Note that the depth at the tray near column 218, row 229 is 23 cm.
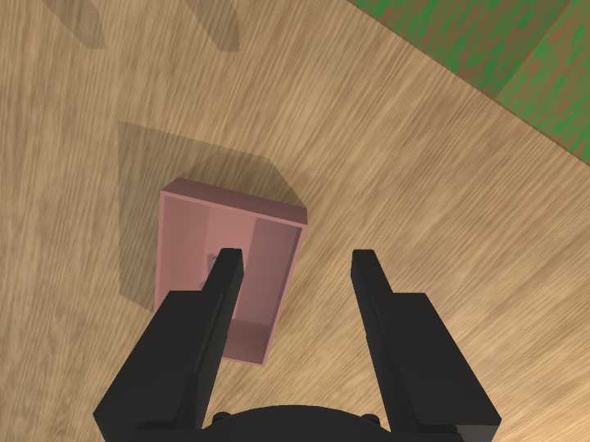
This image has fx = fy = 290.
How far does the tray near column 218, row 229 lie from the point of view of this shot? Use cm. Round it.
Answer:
23 cm.
